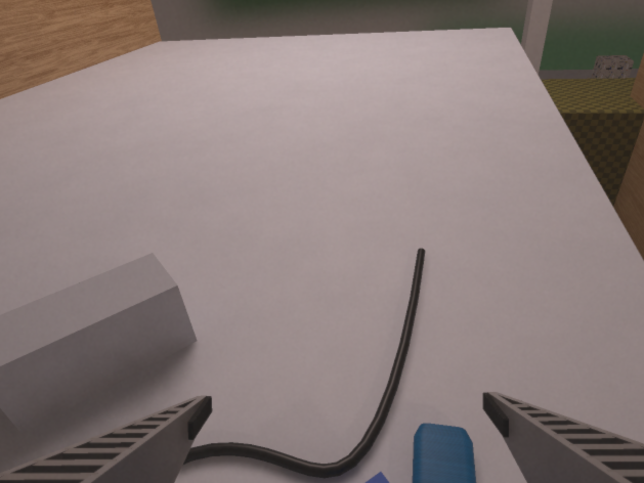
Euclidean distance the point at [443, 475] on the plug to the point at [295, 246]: 23 cm.
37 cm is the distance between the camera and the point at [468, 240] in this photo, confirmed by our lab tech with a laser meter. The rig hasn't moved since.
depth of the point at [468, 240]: 37 cm.
